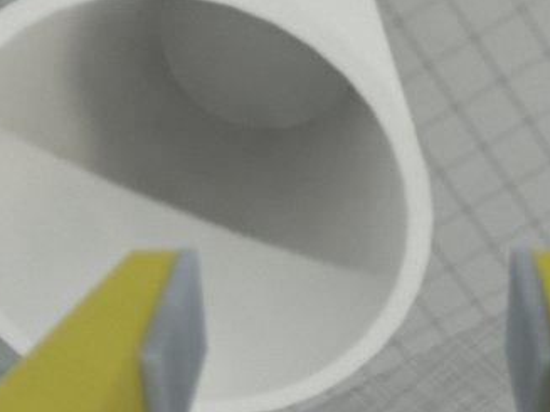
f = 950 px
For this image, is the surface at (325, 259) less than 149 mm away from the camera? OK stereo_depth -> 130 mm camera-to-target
yes
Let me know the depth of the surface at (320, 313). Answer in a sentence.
Relative to the camera, the surface at (320, 313) sits at a depth of 122 mm.
